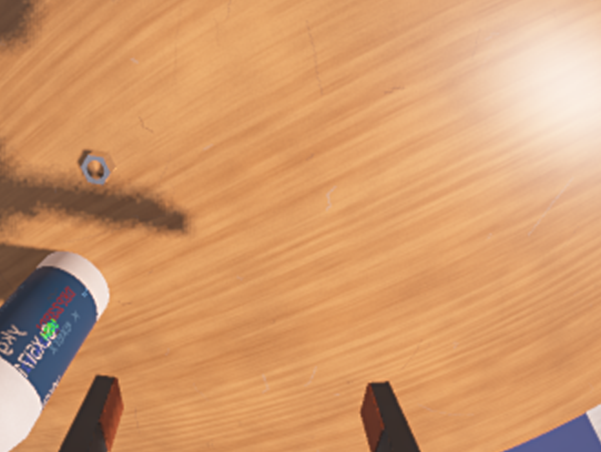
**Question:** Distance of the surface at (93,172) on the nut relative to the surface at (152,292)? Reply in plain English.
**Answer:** Roughly 2.7 in in a straight line.

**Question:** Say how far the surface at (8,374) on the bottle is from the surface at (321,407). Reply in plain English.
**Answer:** 6.8 in or so.

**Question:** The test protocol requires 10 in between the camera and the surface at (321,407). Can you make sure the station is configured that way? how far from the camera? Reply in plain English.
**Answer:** About 9.4 in from the camera.

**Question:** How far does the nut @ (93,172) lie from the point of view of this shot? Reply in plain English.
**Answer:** It's roughly 6.8 in from the lens.

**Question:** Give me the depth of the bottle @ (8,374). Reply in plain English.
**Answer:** I'd say 4.9 in.

